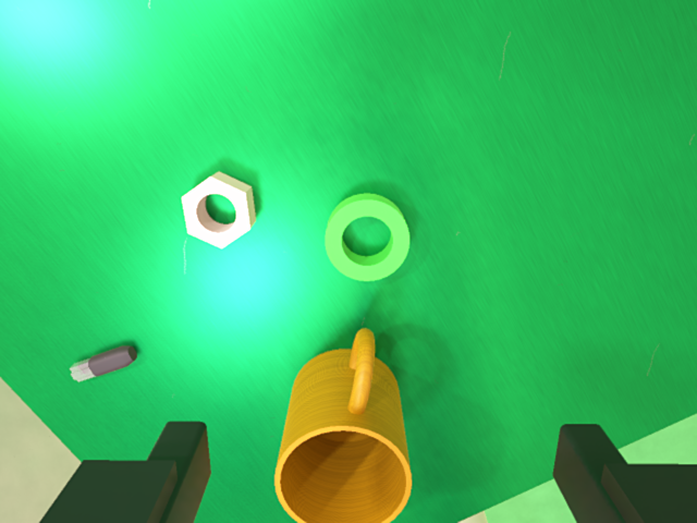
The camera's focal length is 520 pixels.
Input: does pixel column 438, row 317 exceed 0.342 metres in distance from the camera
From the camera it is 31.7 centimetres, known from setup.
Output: No.
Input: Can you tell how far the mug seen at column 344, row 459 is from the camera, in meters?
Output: Approximately 0.327 metres.
